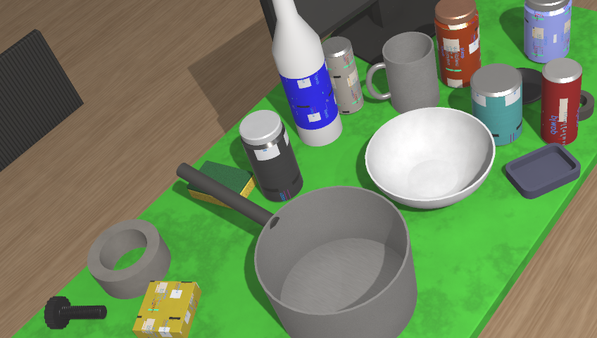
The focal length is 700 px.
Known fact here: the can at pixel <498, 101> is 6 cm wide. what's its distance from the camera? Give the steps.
Real size = 6.0 cm (from the question)
Edges: (472, 104), (522, 104)
Size in the image = 522 - 472 = 50 px
Distance from the camera = focal length * real size / size in the image = 700 * 6.0 / 50 = 84.0 cm
